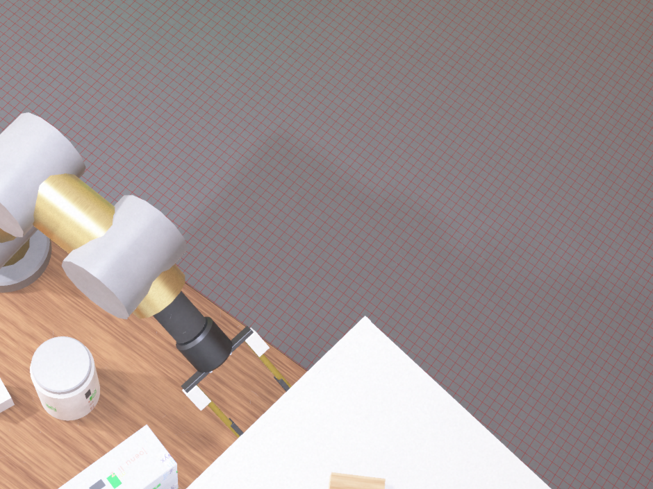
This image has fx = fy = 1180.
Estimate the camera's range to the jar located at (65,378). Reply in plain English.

1.61 m from the camera.

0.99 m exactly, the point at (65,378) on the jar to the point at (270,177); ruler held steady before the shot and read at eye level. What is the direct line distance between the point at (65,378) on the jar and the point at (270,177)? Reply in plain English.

Straight line: 0.99 m.

